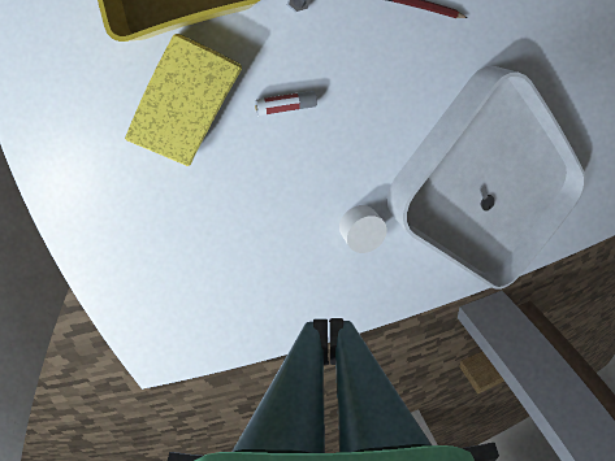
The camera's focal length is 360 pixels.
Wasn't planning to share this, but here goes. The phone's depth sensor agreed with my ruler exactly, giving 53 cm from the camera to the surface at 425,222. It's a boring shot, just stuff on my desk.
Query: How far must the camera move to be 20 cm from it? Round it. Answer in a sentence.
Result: That would be 33 cm.
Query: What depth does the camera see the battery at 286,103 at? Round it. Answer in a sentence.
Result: Seen from the camera, the battery at 286,103 lies at a depth of 38 cm.
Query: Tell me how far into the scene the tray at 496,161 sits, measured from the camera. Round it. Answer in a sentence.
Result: The range from the camera to the tray at 496,161 is 50 cm.
